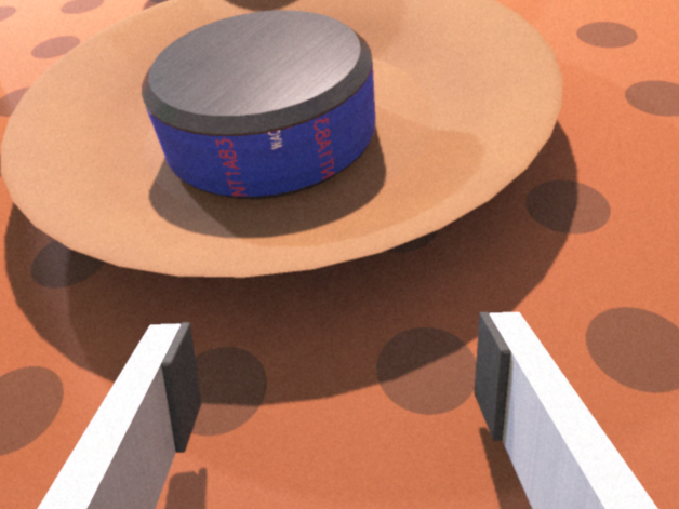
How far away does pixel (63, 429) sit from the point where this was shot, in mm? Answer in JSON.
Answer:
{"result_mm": 149}
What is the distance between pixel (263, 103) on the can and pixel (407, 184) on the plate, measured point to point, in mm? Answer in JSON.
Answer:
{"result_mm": 56}
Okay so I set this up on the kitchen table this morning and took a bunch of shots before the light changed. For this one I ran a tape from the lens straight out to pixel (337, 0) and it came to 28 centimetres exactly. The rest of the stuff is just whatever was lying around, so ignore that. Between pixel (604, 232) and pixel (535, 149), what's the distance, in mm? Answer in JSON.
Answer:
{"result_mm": 36}
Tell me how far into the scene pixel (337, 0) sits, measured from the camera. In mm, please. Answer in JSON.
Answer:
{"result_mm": 280}
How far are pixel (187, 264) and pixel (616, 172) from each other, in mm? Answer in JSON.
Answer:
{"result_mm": 151}
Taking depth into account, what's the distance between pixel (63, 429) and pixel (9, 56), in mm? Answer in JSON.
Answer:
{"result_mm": 251}
